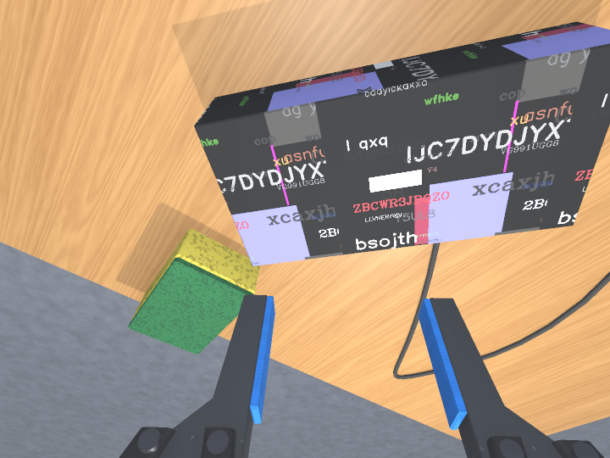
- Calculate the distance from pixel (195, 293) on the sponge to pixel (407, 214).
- approximately 6.6 inches
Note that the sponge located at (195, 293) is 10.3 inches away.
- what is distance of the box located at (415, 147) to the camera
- approximately 6.8 inches
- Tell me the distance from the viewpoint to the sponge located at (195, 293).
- 10.3 inches
